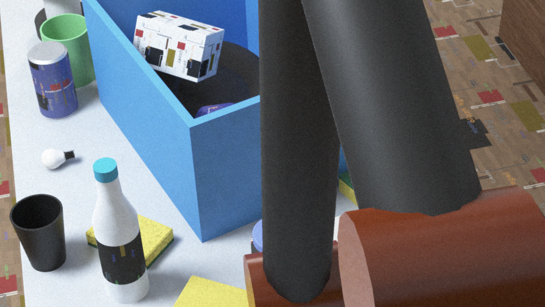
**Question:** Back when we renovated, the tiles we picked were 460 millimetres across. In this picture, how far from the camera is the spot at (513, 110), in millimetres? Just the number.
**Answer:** 3047

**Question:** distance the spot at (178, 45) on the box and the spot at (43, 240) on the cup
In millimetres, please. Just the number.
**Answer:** 378

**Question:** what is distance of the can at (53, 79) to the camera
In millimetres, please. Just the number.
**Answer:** 1646

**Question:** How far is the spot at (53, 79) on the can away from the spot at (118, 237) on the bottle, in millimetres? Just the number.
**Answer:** 446

